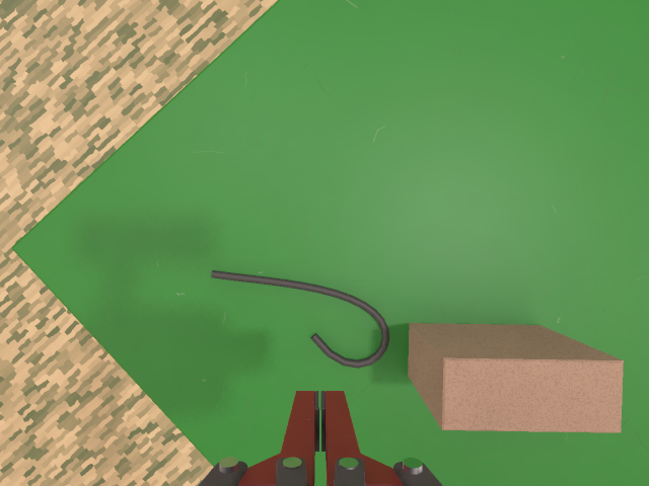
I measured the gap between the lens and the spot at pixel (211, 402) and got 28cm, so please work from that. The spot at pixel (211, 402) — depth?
28cm
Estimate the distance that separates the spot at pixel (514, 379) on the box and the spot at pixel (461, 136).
14.8cm
